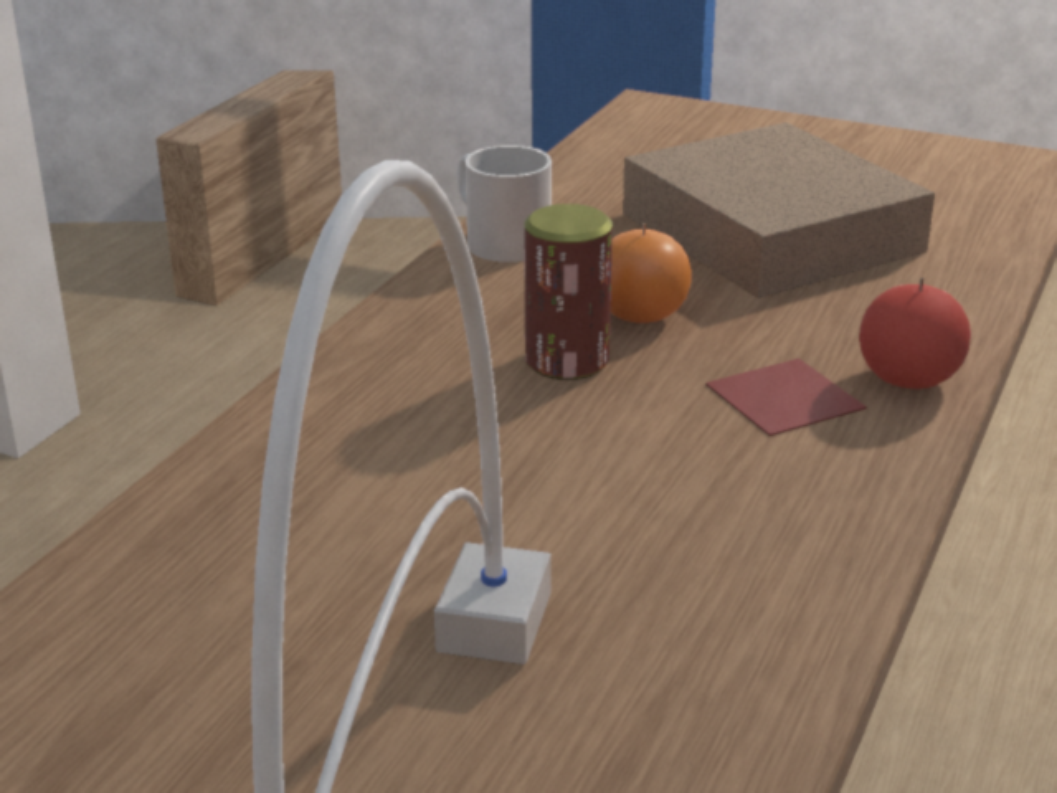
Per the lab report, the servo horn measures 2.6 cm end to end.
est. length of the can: 13 cm.
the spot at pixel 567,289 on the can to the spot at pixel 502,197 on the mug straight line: 23 cm.
